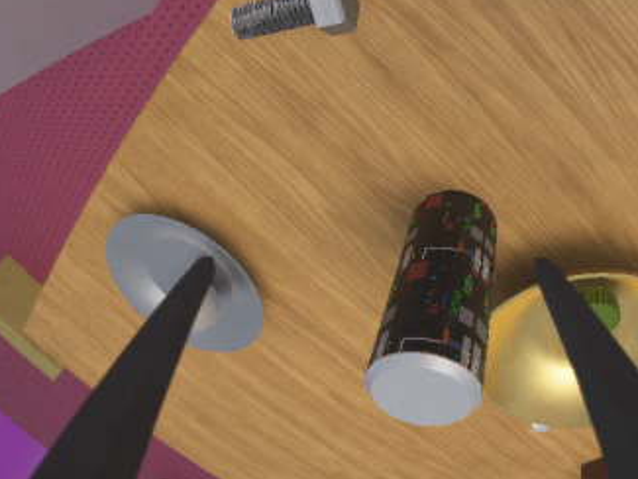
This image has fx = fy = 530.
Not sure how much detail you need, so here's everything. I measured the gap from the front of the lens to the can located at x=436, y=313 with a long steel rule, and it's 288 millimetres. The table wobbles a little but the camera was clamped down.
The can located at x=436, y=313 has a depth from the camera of 288 millimetres.
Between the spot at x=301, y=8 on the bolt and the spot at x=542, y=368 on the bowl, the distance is 385 millimetres.
